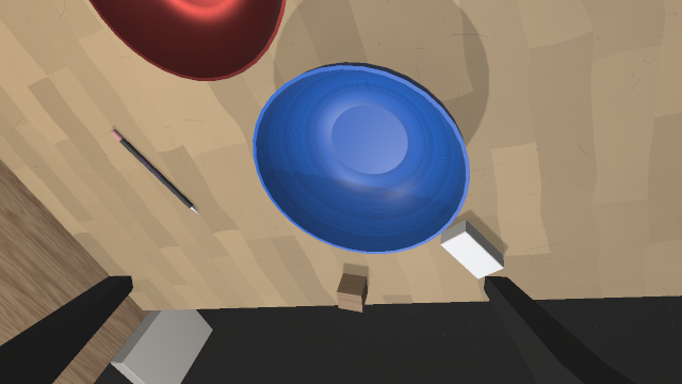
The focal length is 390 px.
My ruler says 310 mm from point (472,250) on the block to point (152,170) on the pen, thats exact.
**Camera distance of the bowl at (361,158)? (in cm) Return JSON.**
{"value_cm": 31}

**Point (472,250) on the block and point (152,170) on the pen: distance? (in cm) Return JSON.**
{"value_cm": 31}

